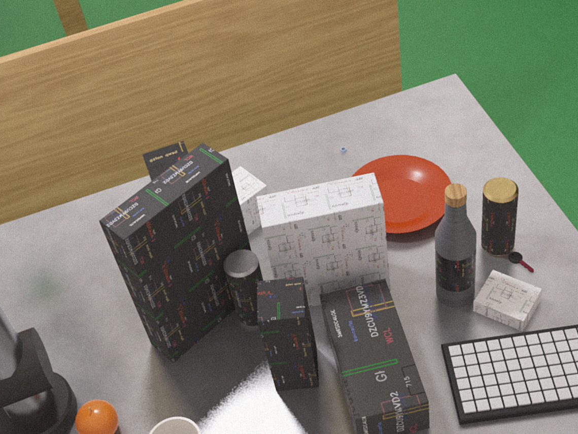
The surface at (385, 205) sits 1.6 m from the camera.
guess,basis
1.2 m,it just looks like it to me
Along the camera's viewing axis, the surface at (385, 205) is 1.6 m out.
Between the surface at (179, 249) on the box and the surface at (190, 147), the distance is 0.8 m.
